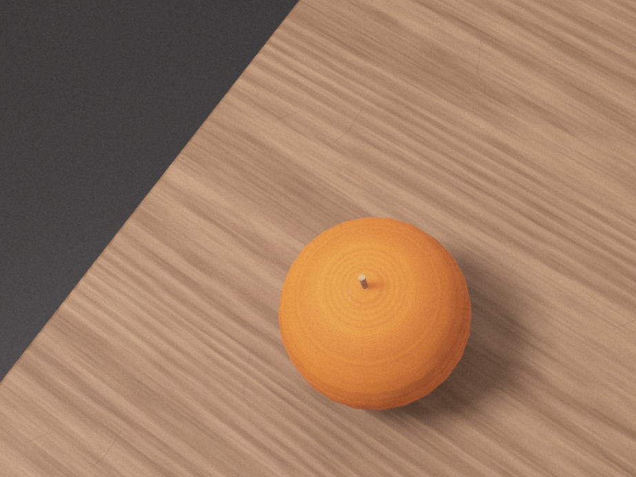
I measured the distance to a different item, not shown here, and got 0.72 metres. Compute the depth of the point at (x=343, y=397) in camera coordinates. 0.465 metres.
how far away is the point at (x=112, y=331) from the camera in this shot 0.536 metres.
